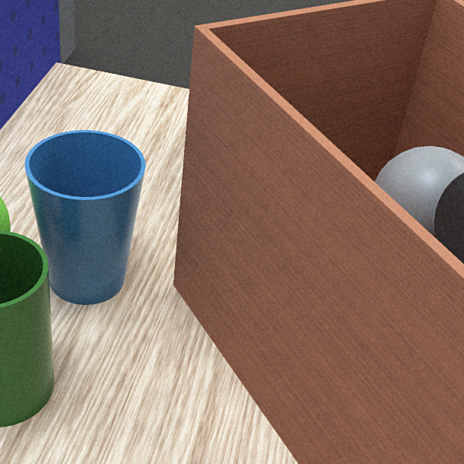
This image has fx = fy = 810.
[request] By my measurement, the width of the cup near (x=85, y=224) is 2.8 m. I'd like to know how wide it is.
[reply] 2.8 m can't be right. It looks like about 2.8 inches.
